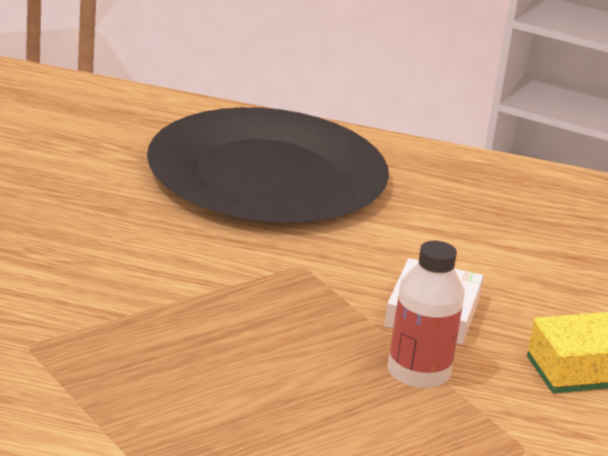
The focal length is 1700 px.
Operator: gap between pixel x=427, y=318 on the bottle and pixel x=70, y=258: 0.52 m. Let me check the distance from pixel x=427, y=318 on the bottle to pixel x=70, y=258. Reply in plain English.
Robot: I get 0.52 m.
